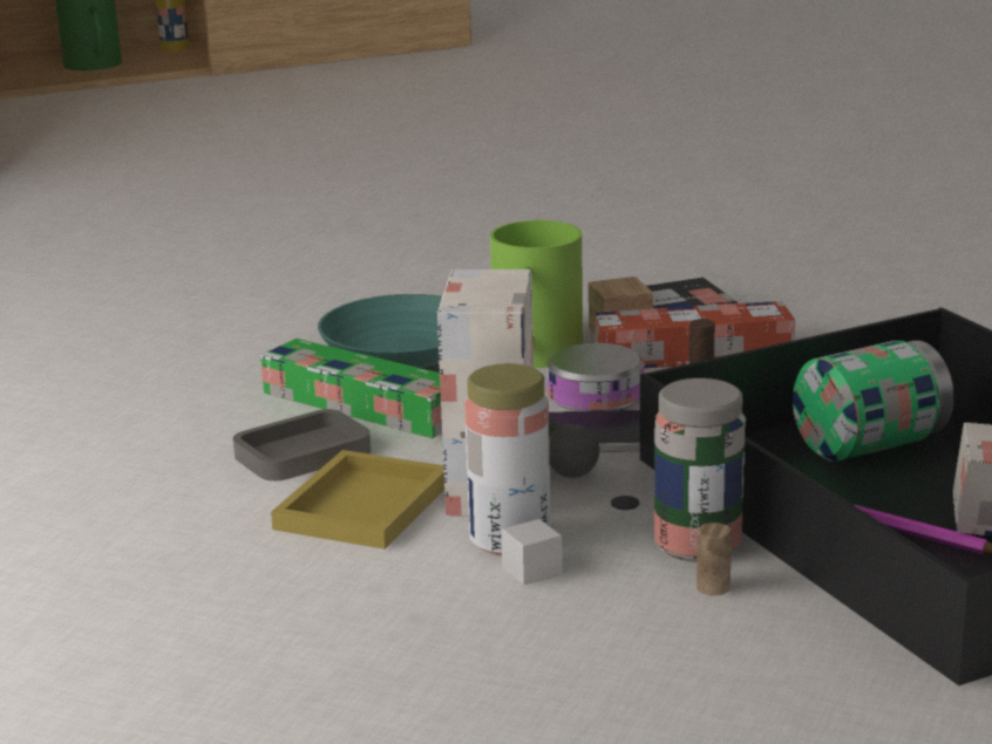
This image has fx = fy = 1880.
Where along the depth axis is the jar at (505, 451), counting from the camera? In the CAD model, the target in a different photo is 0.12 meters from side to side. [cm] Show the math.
Actual size ≈ 5.9 cm
Endpoints: (467, 460), (549, 458)
Apparent size = √((549 − 467)² + (460 − 458)²) = 82 px
Depth = focal length × actual size / apparent size = 1880 × 5.9 / 82 = 135.3 cm
